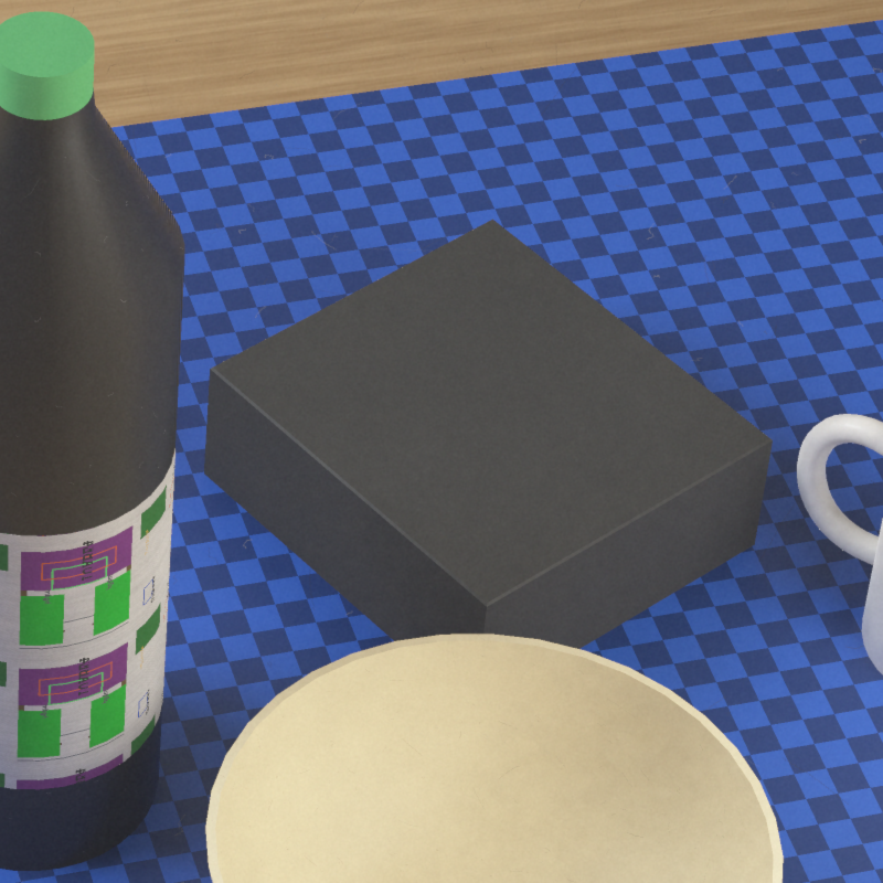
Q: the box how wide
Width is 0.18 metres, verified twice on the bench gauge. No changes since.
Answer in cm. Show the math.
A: True size = 18.0 cm (from the question)
So the width is 18.0 cm.
